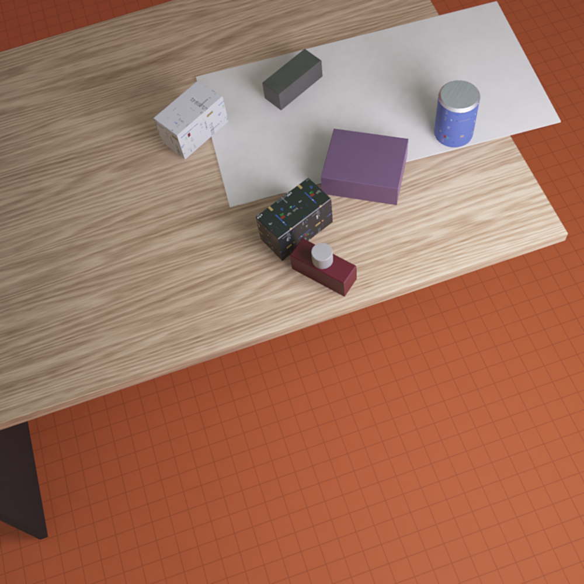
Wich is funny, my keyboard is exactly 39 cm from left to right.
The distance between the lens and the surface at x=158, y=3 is 270 cm.
